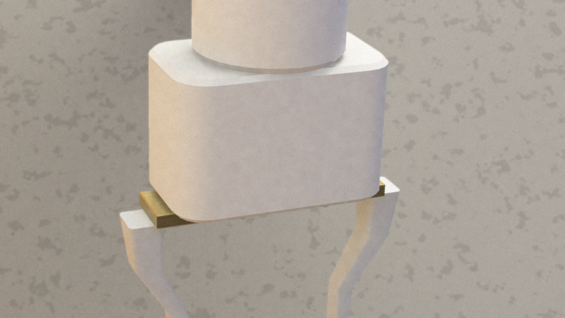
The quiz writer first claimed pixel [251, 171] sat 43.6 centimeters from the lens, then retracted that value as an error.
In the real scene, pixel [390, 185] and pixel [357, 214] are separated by 1.9 centimeters, point to point.
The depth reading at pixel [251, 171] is 46.3 centimeters.
